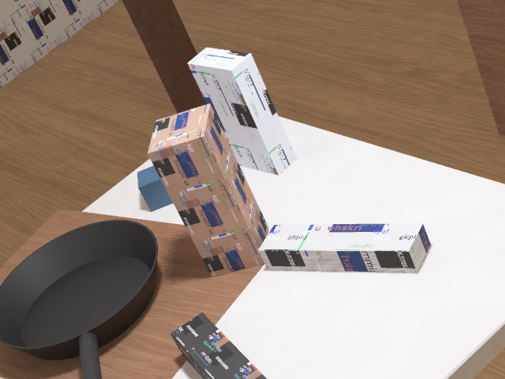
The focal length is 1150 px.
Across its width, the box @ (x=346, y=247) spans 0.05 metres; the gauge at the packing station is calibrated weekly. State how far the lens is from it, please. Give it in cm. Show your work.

Physical size ≈ 5.0 cm (your figure)
Edges: (344, 224), (344, 270)
Apparent size = 270 - 224 = 46 px
Depth = focal length * physical size / apparent size = 1150 * 5.0 / 46 = 125.0 cm
